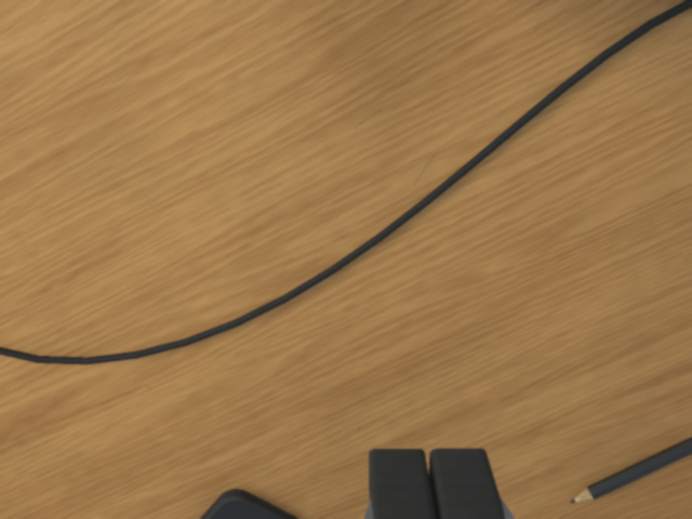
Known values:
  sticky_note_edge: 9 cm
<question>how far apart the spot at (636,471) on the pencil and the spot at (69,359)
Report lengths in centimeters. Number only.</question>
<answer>28</answer>
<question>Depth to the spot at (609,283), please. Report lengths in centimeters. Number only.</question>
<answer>27</answer>
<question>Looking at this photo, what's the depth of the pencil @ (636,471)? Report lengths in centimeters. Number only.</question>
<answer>31</answer>
